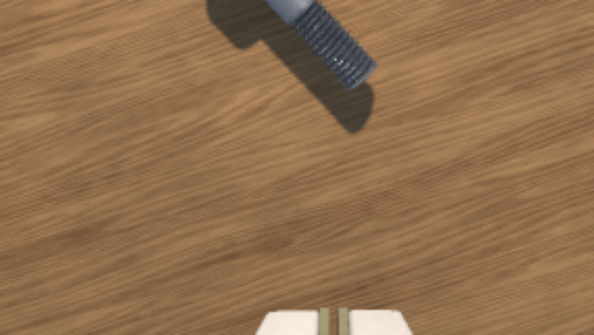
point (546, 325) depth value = 459 millimeters
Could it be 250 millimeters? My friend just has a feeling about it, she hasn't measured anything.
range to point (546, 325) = 459 millimeters
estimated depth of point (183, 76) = 424 millimeters
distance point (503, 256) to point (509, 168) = 50 millimeters
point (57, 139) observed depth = 436 millimeters
